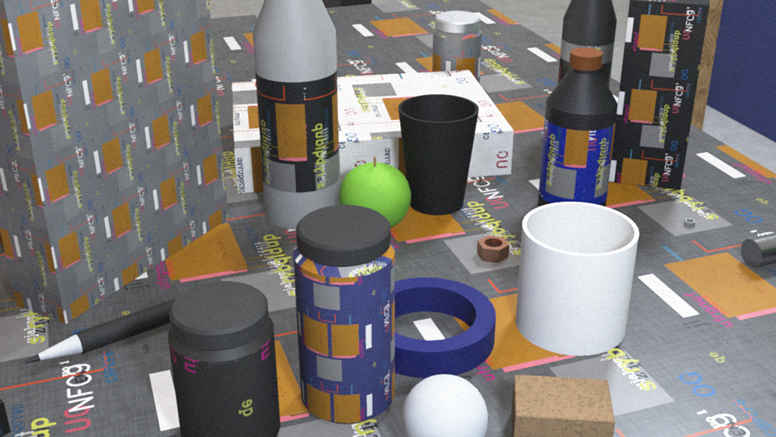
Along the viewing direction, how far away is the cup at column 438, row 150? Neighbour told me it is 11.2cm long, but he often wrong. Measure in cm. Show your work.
True size: about 12.3 cm
Edges: (438, 94), (438, 215)
Size in pixels = 215 - 94 = 121 px
Focal length: about 940 px
Depth = focal length * true size / size in pixels = 940 * 12.3 / 121 = 95.6 cm
